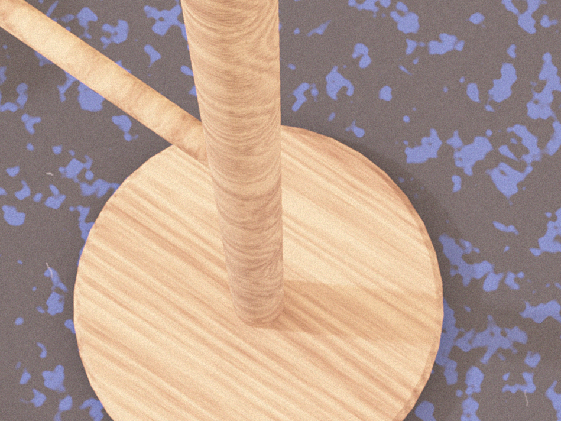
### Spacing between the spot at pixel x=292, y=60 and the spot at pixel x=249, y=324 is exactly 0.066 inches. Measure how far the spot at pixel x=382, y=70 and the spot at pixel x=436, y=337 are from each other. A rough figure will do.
5 inches

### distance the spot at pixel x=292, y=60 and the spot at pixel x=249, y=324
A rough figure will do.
Roughly 5 inches. The 0.066 inches figure must have the wrong number or unit.

